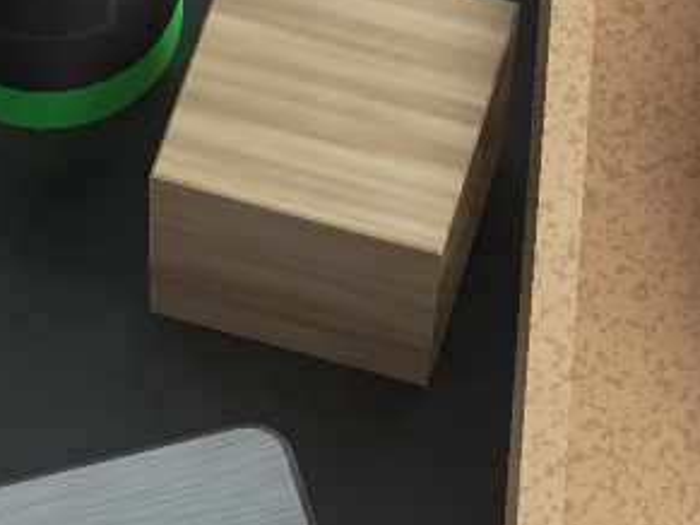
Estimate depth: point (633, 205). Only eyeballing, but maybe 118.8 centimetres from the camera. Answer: about 105.9 centimetres
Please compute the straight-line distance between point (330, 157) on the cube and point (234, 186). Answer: about 2 centimetres
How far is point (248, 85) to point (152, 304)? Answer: about 6.1 centimetres
